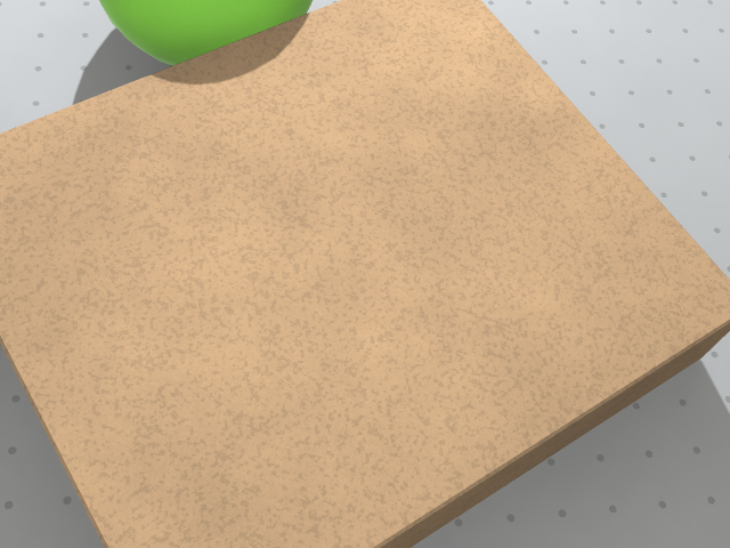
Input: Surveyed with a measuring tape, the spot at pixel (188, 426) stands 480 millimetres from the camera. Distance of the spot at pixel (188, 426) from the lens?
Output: 480 millimetres
